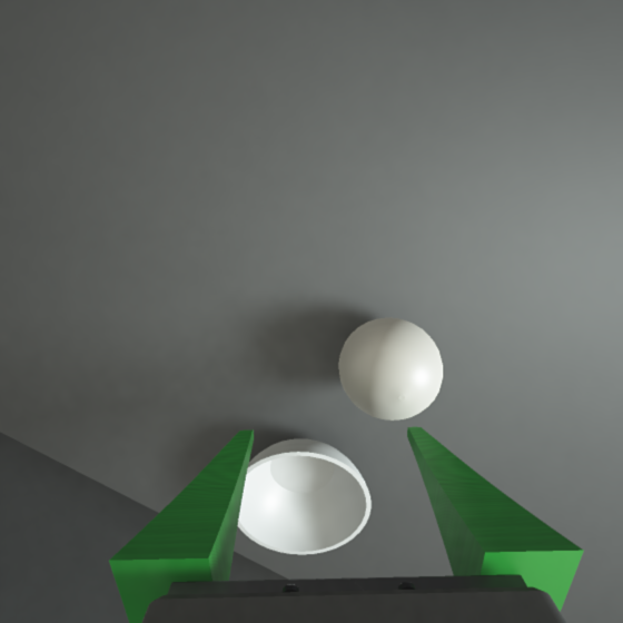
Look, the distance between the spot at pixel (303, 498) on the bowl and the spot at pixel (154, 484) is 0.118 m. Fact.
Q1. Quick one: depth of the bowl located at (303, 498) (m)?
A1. 0.245

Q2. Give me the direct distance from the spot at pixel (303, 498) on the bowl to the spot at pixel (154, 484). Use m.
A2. 0.118

